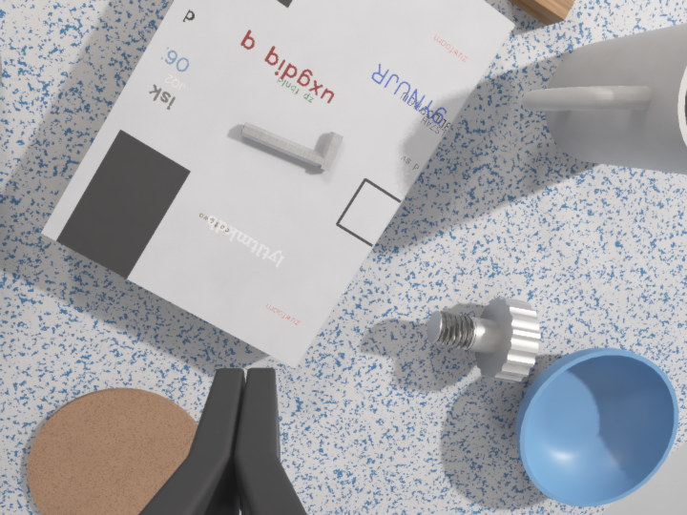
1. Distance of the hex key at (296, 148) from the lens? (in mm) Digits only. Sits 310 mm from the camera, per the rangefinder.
310
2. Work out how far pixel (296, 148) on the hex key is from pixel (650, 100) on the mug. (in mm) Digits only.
163
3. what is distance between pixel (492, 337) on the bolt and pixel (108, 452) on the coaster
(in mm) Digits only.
237
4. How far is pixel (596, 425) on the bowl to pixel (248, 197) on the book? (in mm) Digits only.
281
